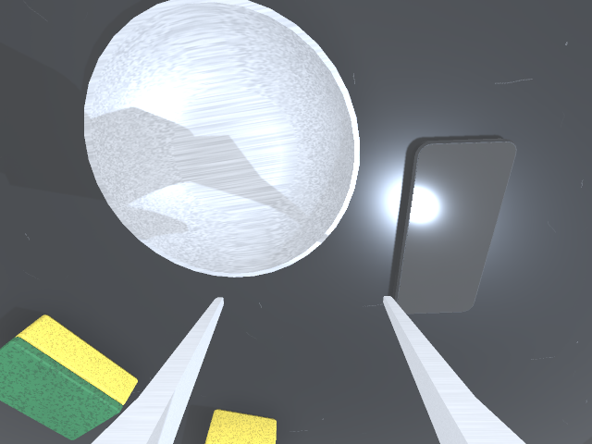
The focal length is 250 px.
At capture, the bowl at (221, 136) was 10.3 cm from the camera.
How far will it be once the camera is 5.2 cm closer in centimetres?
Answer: It works out to 5.1 cm.
